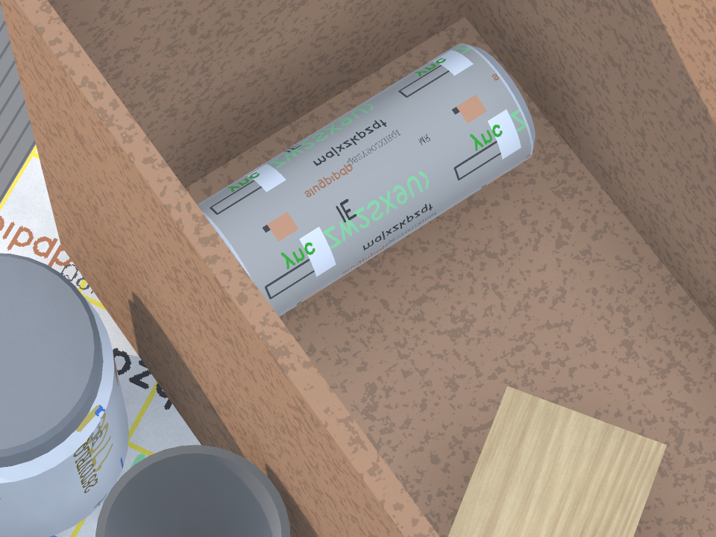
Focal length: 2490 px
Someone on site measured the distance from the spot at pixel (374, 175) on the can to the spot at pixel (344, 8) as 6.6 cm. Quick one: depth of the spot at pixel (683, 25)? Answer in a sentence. The depth of the spot at pixel (683, 25) is 84.8 cm.
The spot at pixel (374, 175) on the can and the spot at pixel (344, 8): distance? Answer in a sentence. A straight line from the spot at pixel (374, 175) on the can to the spot at pixel (344, 8) would be 6.6 cm long.
